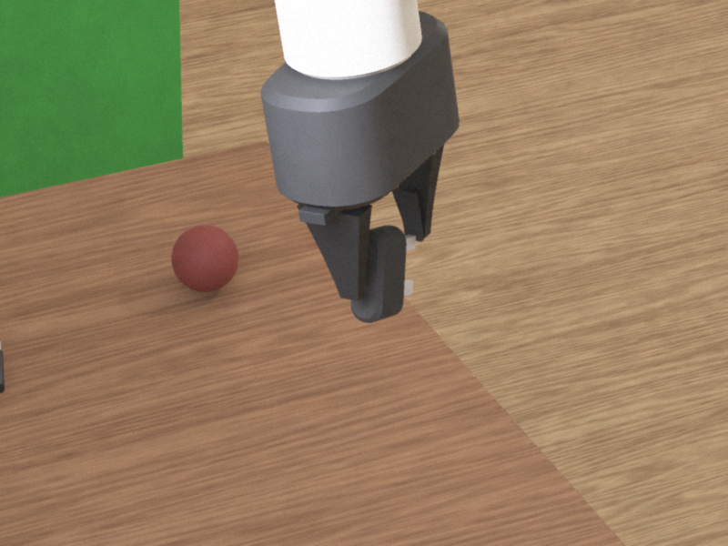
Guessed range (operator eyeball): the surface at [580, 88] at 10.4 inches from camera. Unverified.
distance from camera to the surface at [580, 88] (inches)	160.2
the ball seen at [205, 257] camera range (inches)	69.6
